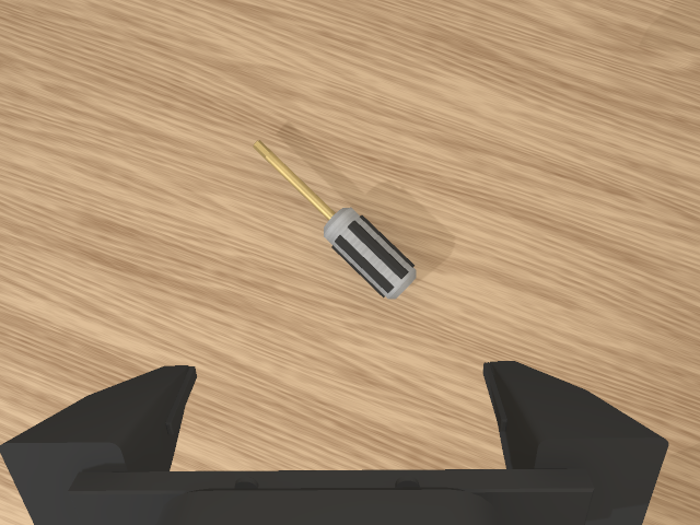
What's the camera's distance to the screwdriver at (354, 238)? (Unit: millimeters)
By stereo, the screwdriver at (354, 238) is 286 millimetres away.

286 millimetres

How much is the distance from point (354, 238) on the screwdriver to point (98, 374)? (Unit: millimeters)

around 168 millimetres

